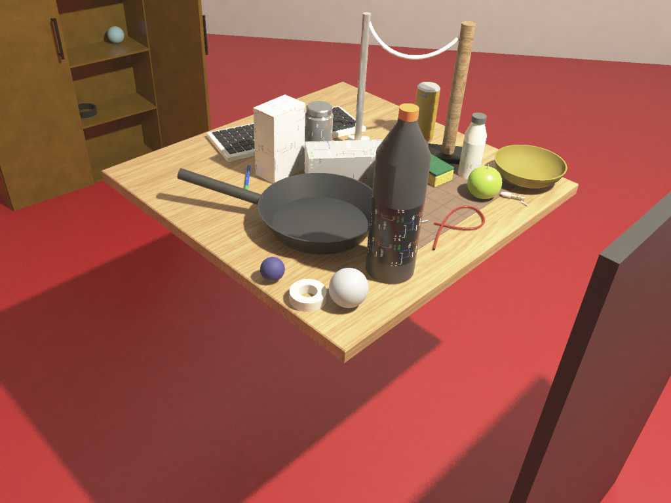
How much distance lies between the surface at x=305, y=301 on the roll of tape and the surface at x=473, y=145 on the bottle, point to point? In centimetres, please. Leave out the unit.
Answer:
55.7
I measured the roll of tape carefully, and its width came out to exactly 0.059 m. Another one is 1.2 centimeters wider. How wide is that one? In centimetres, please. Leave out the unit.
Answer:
7.1
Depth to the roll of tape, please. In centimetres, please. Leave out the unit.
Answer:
106.1
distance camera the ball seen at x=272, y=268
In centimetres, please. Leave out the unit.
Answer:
109.8
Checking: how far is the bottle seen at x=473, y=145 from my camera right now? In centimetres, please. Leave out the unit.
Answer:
137.5
